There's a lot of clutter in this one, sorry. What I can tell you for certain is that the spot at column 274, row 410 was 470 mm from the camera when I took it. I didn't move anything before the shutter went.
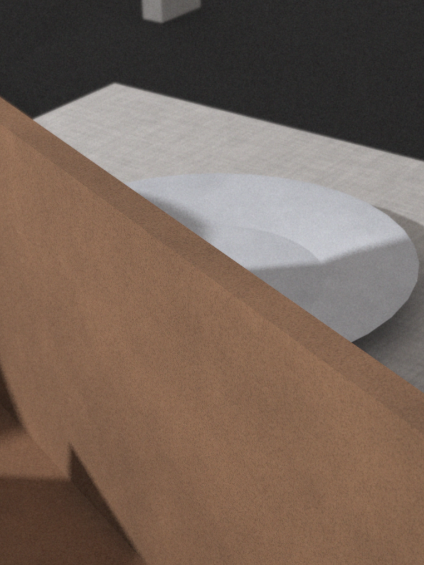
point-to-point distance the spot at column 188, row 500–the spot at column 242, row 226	366 mm.
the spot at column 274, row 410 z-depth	470 mm.
